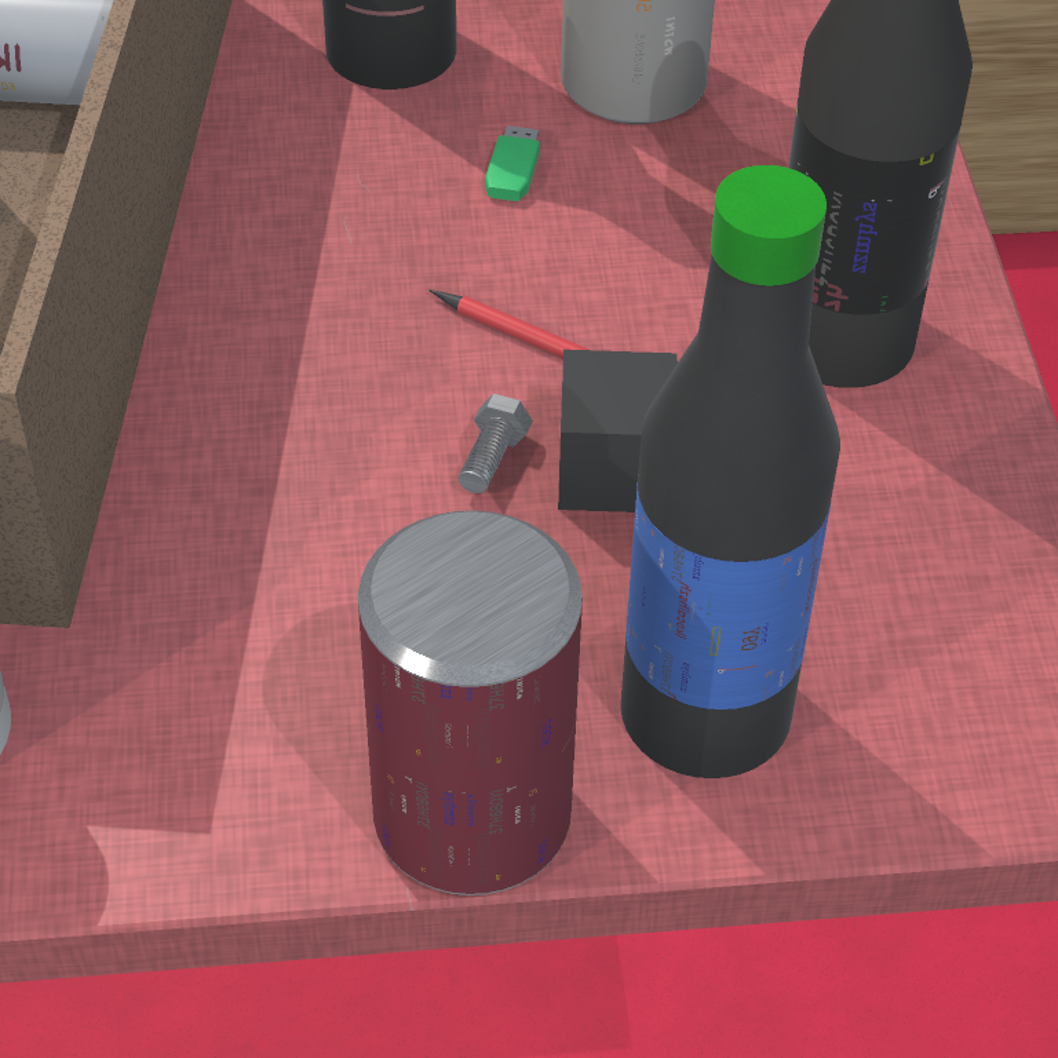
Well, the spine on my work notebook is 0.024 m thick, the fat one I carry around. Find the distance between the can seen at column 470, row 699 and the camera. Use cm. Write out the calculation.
Actual size ~ 6.3 cm
Opposite edges: (365, 703), (576, 703)
Apparent size = 576 - 365 = 211 px
Focal length ~ 2200 px
Distance from the camera = focal length * actual size / apparent size = 2200 * 6.3 / 211 = 65.7 cm
